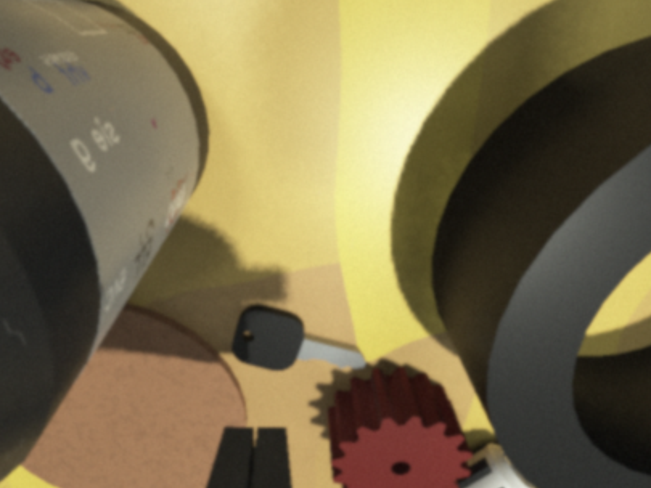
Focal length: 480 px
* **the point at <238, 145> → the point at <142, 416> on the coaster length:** 10 cm
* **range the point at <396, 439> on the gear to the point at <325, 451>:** 4 cm
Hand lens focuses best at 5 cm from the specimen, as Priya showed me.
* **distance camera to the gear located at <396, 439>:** 14 cm
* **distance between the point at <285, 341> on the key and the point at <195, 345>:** 3 cm
